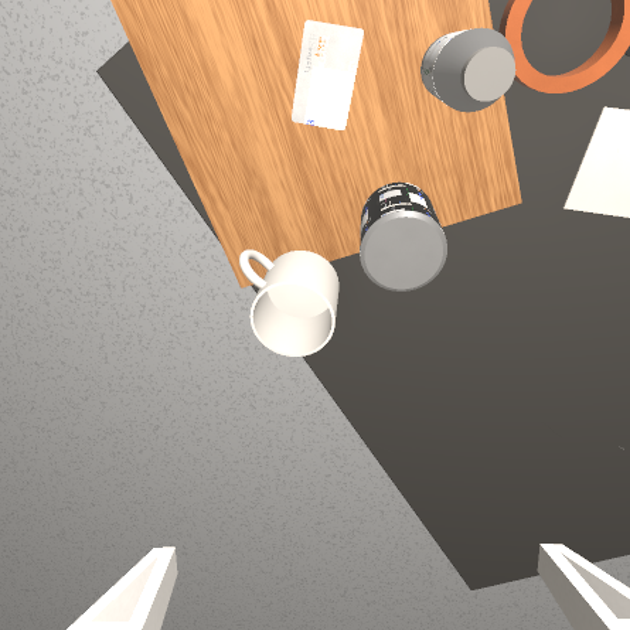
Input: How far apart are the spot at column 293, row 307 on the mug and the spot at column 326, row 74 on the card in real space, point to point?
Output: 24.8 cm
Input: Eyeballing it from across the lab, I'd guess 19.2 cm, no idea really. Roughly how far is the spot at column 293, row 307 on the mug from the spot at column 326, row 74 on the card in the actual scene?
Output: 24.8 cm
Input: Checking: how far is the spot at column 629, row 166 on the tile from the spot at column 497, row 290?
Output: 16.3 cm
